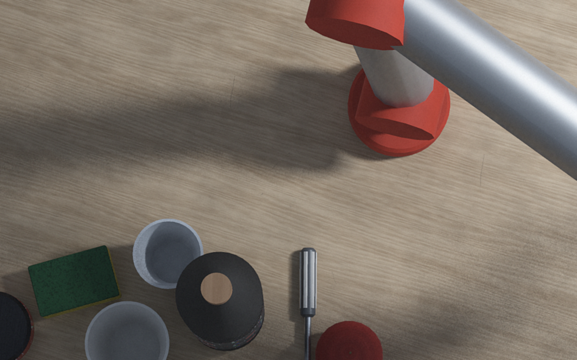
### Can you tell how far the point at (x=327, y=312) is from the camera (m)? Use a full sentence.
Seen from the camera, the point at (x=327, y=312) lies at a depth of 2.06 m.

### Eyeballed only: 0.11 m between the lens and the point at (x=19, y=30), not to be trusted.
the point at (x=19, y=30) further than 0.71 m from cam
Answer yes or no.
yes

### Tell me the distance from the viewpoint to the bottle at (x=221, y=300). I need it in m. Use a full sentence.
The bottle at (x=221, y=300) has a depth from the camera of 1.75 m.

